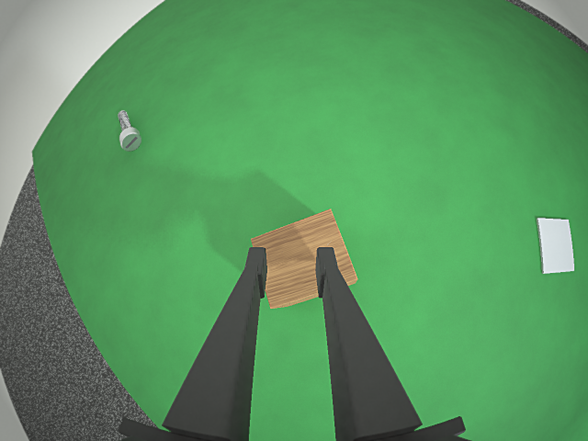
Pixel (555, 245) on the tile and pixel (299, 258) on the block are 24.4 centimeters apart.
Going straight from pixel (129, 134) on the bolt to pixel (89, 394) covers 200.9 centimeters.
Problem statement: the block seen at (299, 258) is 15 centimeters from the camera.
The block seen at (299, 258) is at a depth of 15 centimeters.
